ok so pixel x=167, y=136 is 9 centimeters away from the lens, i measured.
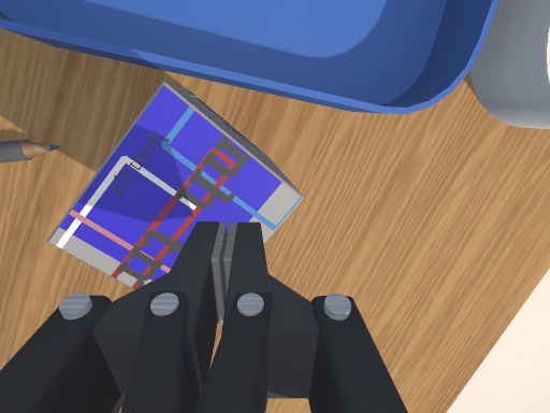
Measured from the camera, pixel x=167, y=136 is 9 centimeters away.
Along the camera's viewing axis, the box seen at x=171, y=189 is 10 centimeters out.
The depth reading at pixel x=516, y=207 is 22 centimeters.
